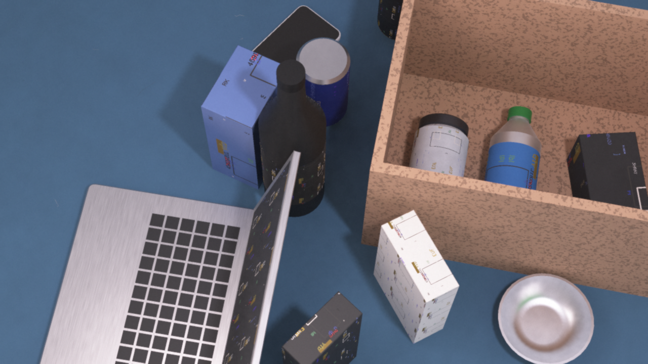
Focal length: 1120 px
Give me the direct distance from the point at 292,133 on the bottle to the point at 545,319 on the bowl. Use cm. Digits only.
39.7
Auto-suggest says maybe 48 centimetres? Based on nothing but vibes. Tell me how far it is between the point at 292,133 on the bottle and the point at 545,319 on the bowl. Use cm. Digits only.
39.7
